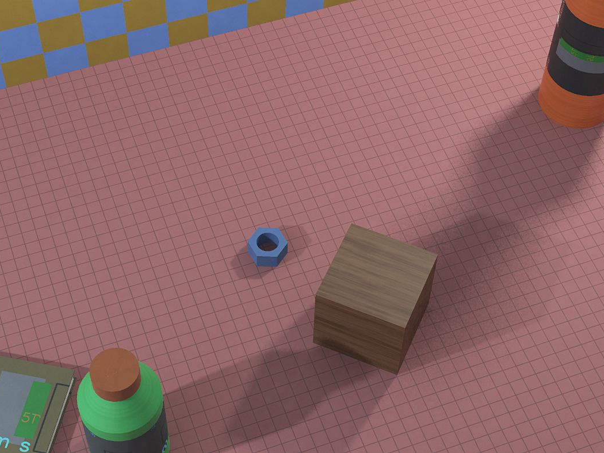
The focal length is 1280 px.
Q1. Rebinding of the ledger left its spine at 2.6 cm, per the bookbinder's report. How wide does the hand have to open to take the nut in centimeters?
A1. 2.9 cm

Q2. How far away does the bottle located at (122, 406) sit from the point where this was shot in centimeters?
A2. 77.6 cm

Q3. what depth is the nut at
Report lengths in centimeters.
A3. 95.3 cm

